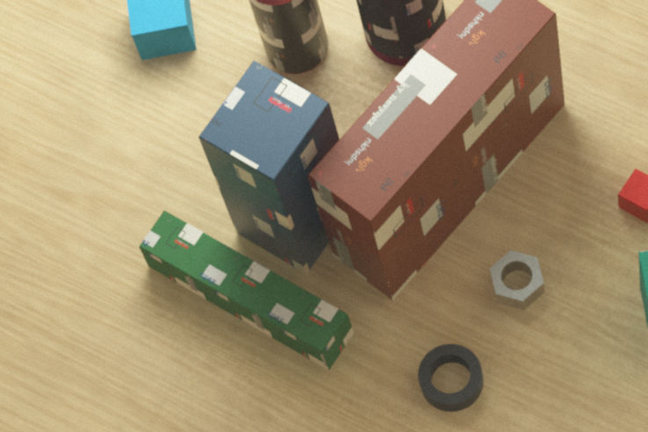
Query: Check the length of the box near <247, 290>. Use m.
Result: about 0.18m
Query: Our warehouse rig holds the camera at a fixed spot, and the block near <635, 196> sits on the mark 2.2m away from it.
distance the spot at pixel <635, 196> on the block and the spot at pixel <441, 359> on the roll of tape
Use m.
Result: about 0.2m
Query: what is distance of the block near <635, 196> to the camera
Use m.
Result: 2.2m
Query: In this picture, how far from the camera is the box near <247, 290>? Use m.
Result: about 2.2m
